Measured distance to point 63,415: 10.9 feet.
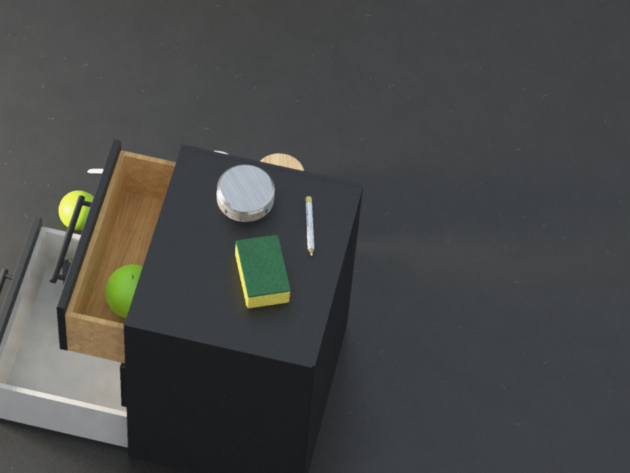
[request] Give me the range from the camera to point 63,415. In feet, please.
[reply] 10.9 feet
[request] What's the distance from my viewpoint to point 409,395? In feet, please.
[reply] 11.3 feet
